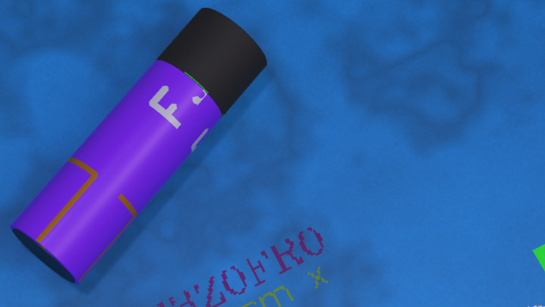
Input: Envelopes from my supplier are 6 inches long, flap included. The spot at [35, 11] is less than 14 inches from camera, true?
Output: no
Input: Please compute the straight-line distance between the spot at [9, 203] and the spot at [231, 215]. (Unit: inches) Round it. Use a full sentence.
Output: The direct distance between the spot at [9, 203] and the spot at [231, 215] works out to 2 inches.
